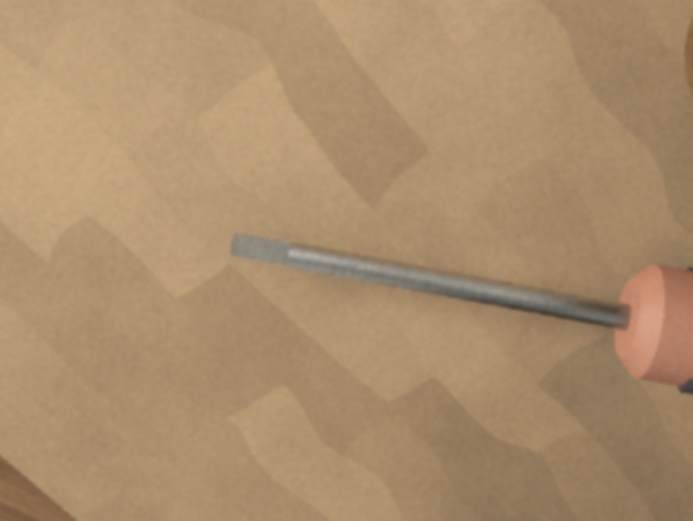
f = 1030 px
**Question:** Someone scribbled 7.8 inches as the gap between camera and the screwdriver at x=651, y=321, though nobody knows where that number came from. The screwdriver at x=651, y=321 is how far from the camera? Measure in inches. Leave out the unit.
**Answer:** 6.7

